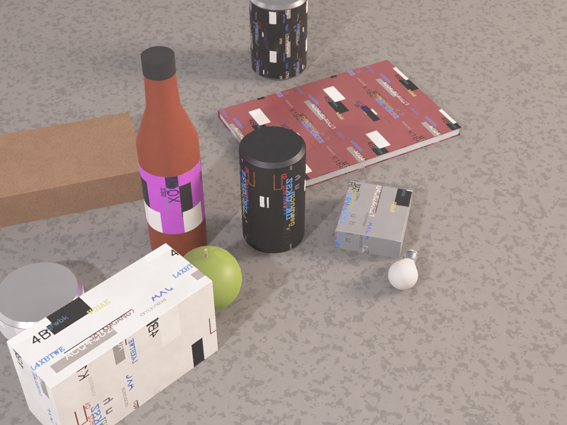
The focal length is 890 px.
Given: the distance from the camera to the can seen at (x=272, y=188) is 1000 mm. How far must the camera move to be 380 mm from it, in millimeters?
It works out to 620 mm.

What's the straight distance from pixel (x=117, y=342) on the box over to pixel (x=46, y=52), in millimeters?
It comes to 720 mm.

